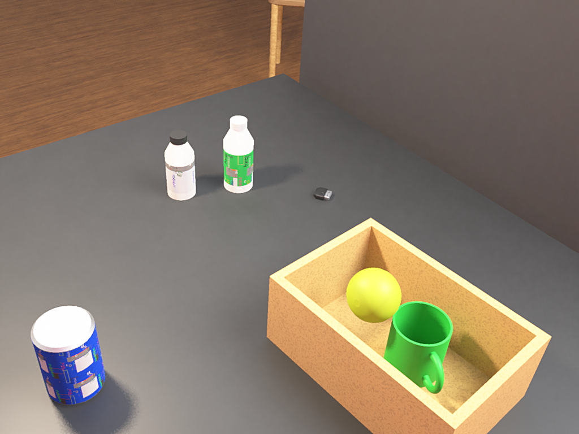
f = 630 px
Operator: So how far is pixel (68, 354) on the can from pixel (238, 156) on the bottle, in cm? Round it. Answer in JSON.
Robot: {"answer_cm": 50}
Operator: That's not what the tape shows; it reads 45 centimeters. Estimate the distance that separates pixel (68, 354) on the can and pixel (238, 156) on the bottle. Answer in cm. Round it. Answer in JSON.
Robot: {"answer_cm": 45}
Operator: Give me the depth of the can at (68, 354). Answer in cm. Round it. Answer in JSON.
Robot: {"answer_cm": 67}
